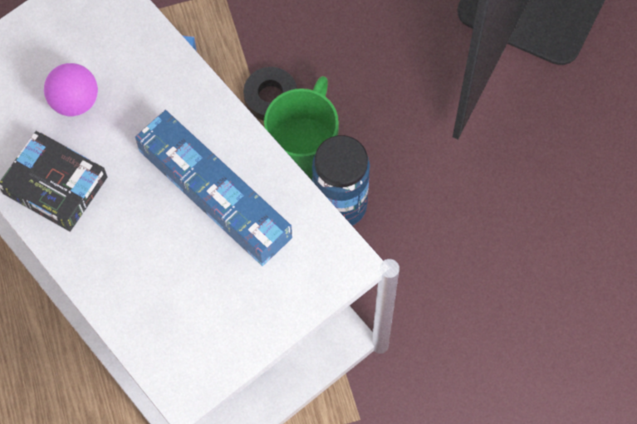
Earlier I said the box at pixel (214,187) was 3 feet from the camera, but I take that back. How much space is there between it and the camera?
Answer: 5 feet
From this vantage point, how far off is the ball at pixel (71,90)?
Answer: 5.1 feet
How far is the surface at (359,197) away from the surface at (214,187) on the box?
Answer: 1 foot
